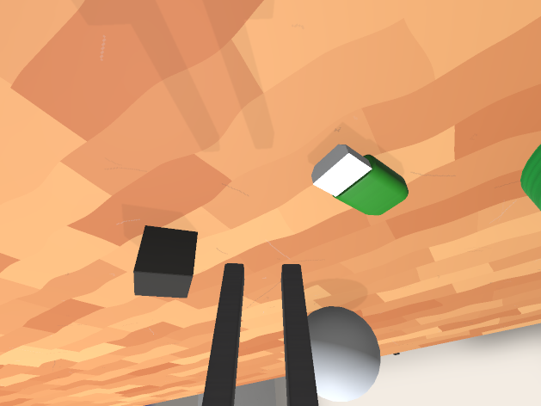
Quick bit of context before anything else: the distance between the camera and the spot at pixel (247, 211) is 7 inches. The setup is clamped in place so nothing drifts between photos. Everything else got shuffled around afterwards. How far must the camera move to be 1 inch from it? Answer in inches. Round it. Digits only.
6

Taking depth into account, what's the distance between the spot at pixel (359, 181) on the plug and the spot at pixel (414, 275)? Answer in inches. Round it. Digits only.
7

